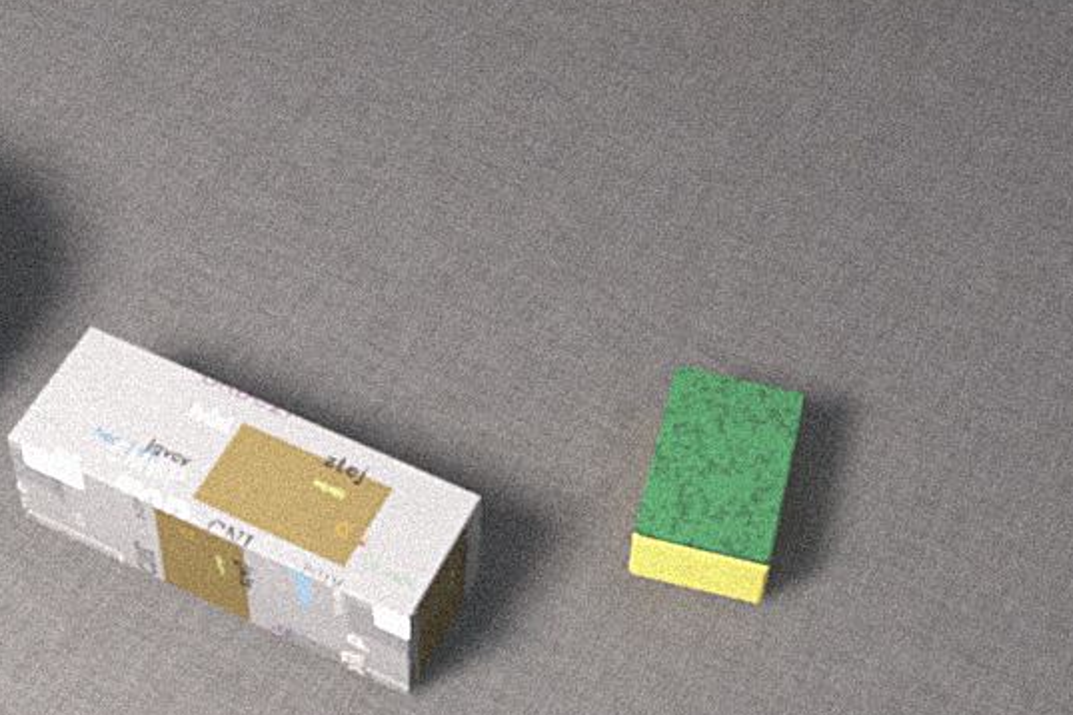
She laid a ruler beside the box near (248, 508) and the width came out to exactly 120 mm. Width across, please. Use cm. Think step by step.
Real size = 12.0 cm, as given
No estimate is needed, so the answer is 12.0 cm.
